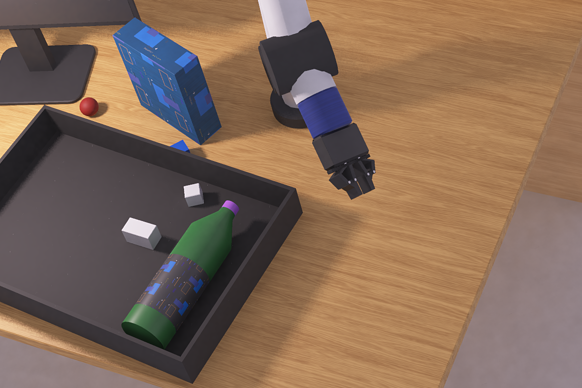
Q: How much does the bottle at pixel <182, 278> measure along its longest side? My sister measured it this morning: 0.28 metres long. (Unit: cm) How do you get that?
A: True span = 28.0 cm (from the question)
No estimate is needed, so the answer is 28.0 cm.
